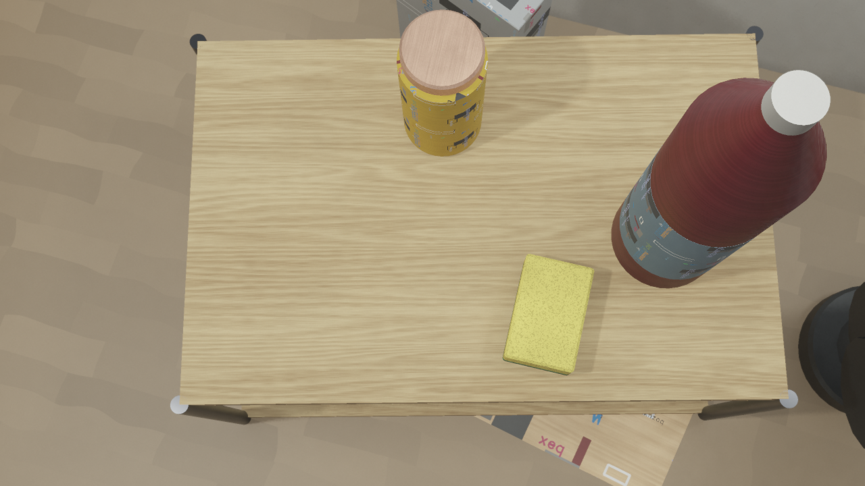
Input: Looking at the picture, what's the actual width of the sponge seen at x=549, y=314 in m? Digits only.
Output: 0.056
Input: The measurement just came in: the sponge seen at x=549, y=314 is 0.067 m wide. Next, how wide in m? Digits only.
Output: 0.067
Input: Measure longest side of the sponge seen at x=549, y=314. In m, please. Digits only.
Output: 0.104
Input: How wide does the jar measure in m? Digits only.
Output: 0.075
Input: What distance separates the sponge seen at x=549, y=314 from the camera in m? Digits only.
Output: 0.886
